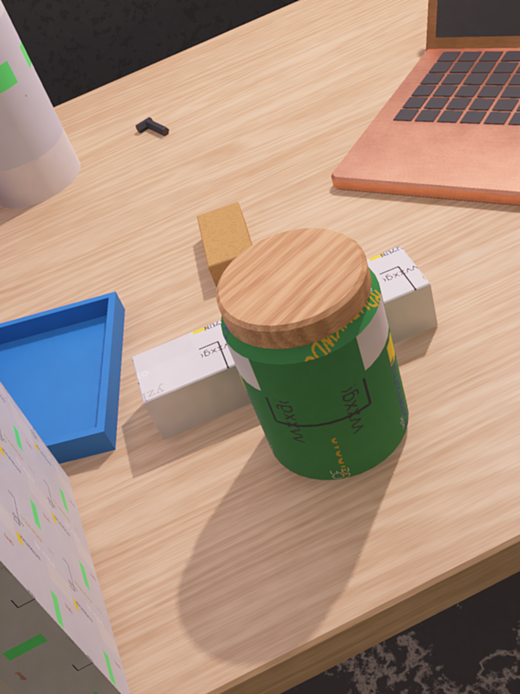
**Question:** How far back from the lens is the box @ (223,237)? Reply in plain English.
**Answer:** The box @ (223,237) sits about 60.1 centimetres away.

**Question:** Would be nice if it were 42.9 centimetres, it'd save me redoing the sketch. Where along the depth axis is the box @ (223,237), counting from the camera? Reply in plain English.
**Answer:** Its depth is about 60.1 centimetres.

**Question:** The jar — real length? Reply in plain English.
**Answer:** Estimated 13.3 centimetres.

